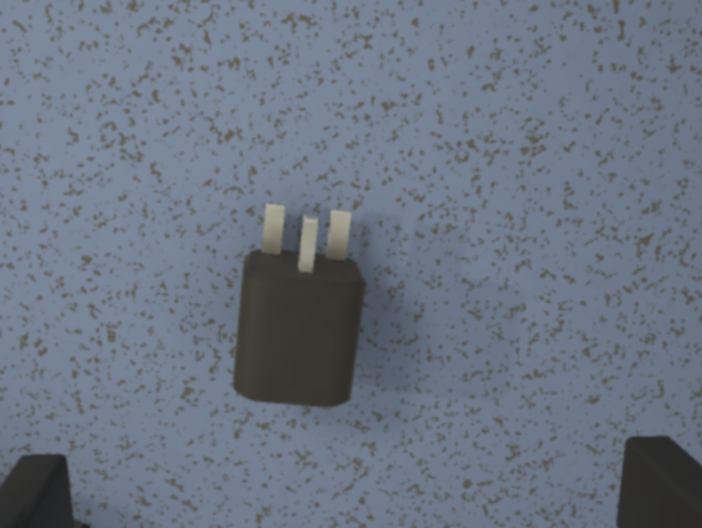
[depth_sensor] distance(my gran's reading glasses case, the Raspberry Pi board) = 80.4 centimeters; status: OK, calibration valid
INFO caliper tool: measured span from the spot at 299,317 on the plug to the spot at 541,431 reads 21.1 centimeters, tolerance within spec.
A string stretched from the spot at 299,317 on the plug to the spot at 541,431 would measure 21.1 centimeters.
